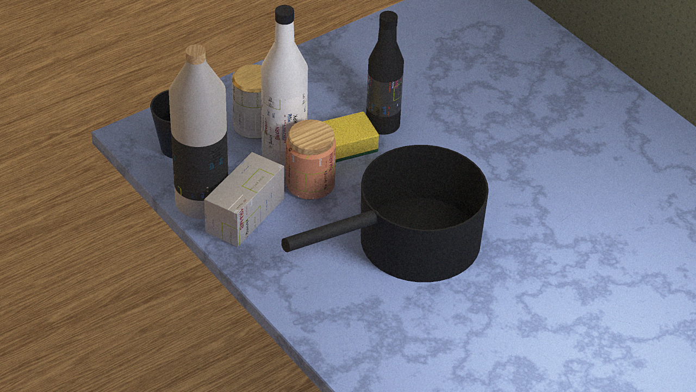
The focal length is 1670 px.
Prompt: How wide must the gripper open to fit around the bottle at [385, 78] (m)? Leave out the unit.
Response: 0.06

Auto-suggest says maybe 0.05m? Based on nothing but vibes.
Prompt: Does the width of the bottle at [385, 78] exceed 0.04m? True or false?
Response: True

